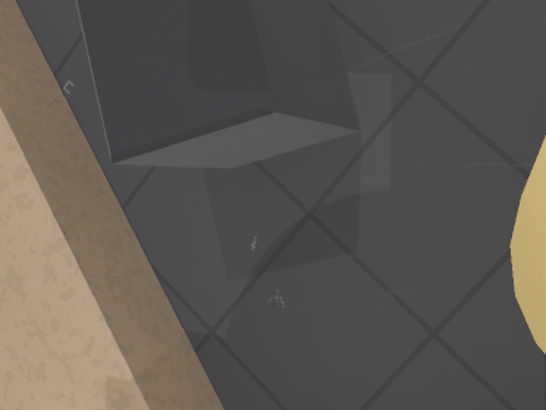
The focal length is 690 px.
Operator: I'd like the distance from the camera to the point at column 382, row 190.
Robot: ~0.133m
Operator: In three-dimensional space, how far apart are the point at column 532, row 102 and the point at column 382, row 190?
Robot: ~0.033m
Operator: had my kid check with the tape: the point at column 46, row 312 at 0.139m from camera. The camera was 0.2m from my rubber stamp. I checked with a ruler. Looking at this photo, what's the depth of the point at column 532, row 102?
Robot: ~0.12m
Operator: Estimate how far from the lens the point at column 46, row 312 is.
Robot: 0.139m
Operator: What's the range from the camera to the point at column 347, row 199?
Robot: ~0.136m
